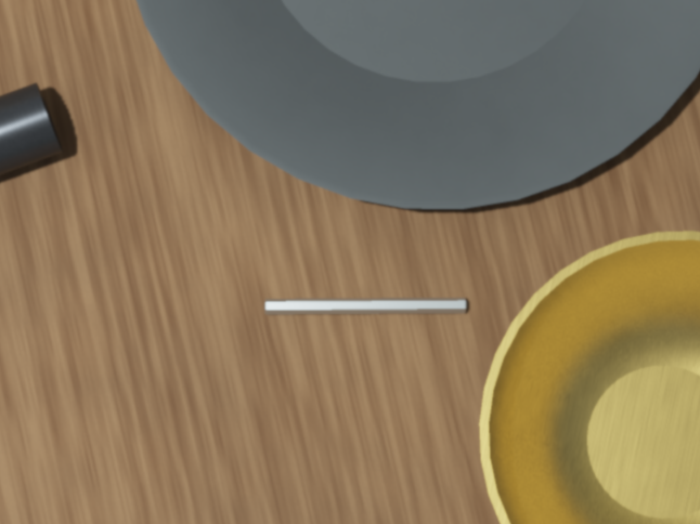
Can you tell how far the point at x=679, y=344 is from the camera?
About 32.3 inches
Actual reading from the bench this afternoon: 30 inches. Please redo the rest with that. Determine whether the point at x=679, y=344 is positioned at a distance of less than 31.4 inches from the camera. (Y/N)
Y
